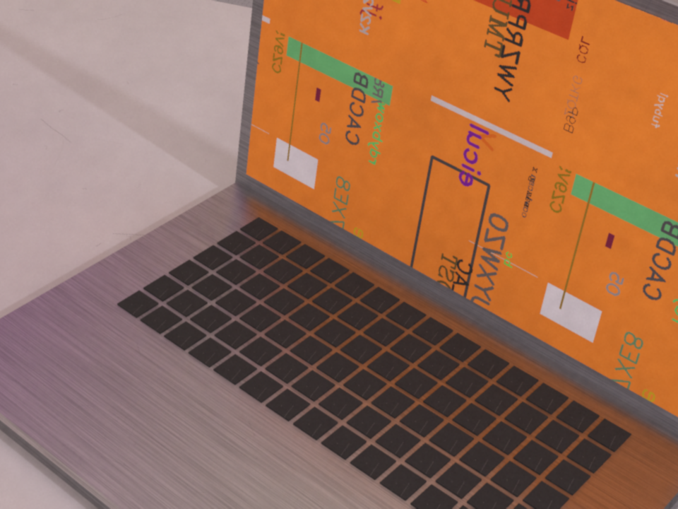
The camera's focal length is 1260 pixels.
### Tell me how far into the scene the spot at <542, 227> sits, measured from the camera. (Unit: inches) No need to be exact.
26

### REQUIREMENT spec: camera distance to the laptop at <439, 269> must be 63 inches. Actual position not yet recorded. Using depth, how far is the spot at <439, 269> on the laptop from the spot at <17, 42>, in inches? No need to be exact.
16

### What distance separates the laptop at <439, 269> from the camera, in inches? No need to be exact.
28

